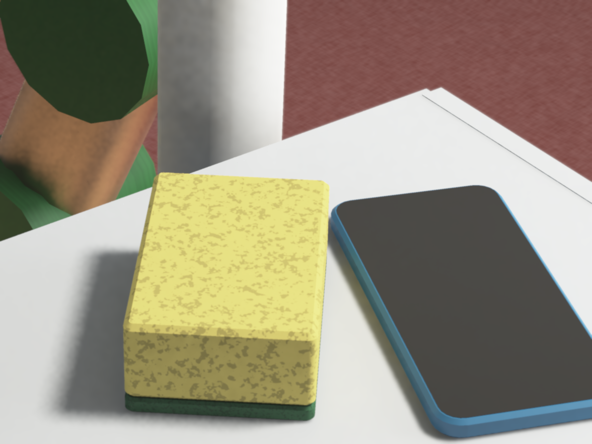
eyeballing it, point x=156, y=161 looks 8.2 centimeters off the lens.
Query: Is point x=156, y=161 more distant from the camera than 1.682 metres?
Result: yes
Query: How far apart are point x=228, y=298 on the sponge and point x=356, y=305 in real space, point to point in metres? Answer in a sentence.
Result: Point x=228, y=298 on the sponge and point x=356, y=305 are 0.076 metres apart.
